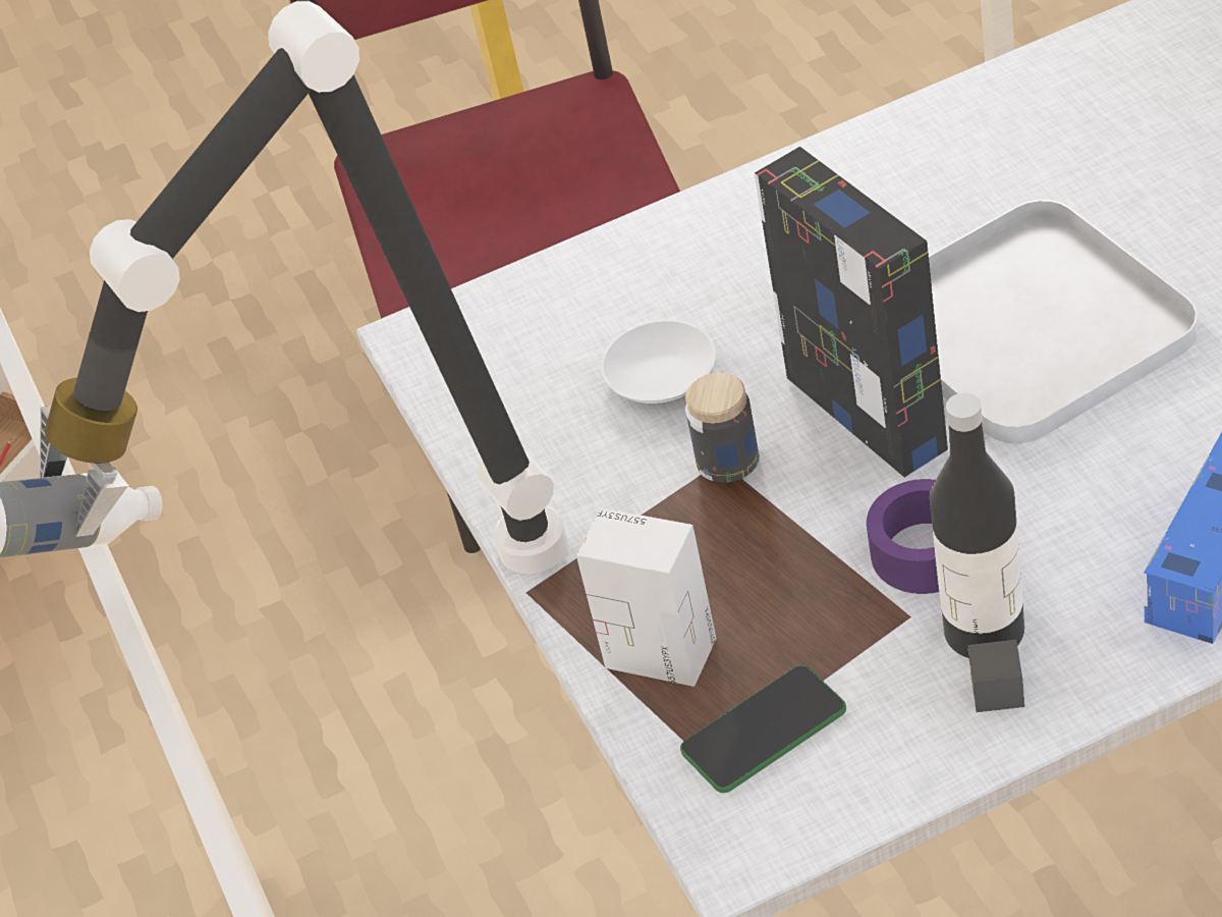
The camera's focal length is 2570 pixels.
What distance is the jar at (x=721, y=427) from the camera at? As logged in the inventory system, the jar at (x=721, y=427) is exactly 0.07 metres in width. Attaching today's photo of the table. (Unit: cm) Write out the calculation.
Actual size = 7.0 cm (given)
Endpoints: (689, 433), (752, 421)
Apparent size = sqrt((752 - 689)**2 + (433 - 421)**2) = 64 px
Distance = focal length * actual size / apparent size = 2570 * 7.0 / 64 = 281.1 cm
